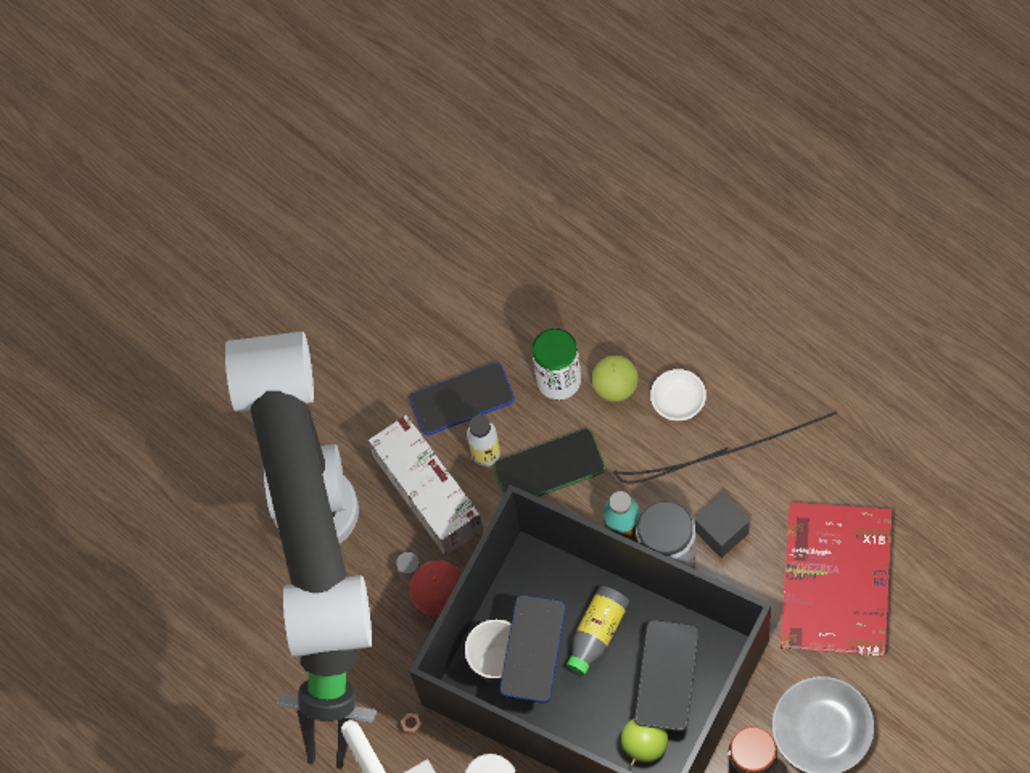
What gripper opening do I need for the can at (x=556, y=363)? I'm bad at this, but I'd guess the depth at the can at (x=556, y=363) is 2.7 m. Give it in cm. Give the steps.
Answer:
Distance from the camera ≈ 391.4 cm
Edges: (535, 366), (578, 360)
Apparent span = √((578 − 535)² + (366 − 360)²) = 43 px
Focal length ≈ 2730 px
Physical span = distance from the camera × apparent span ÷ focal length = 391.4 × 43 ÷ 2730 = 6.2 cm
